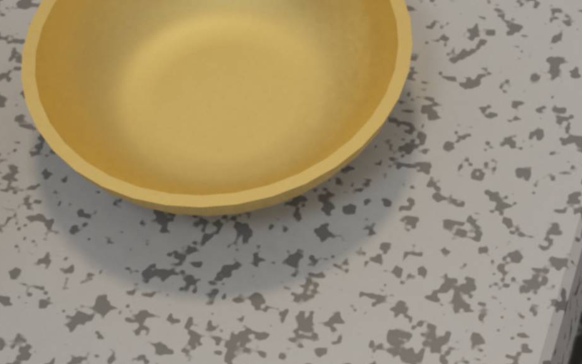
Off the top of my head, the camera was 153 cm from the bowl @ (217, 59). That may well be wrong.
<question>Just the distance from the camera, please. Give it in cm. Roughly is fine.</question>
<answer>54 cm</answer>
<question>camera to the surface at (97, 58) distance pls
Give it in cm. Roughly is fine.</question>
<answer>54 cm</answer>
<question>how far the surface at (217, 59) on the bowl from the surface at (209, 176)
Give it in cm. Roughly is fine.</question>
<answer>3 cm</answer>
